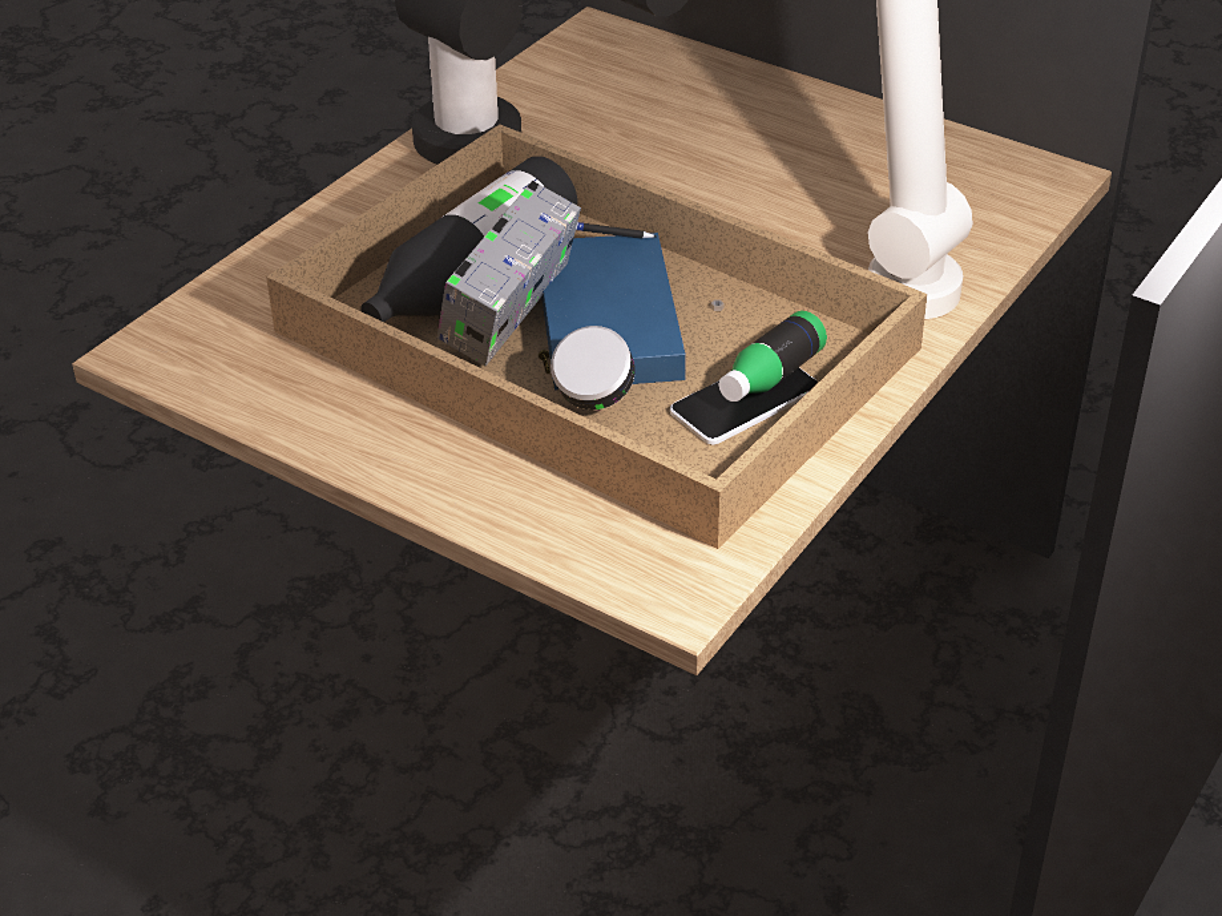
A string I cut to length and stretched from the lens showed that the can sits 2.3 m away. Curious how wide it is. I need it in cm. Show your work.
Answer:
Distance = 230.0 cm (as stated)
Endpoints: (558, 385), (628, 350)
Size in pixels = sqrt((628 - 558)**2 + (385 - 350)**2) = 78 px
Focal length ~ 1920 px
True size = distance * size in pixels / focal length = 230.0 * 78 / 1920 = 9.3 cm
